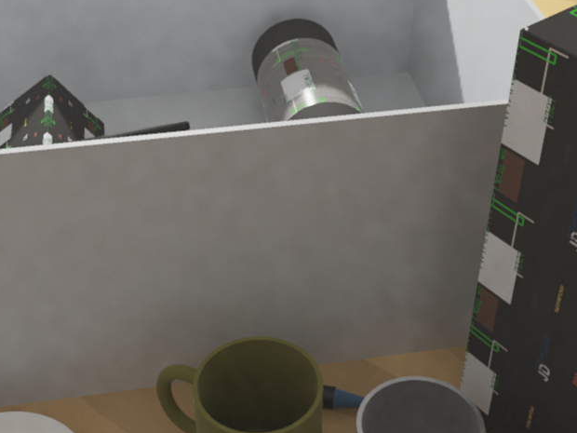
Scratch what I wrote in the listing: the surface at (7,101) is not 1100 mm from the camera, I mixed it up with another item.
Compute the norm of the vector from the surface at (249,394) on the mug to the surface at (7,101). 489 mm
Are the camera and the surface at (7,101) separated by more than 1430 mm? no
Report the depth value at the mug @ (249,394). 649 mm
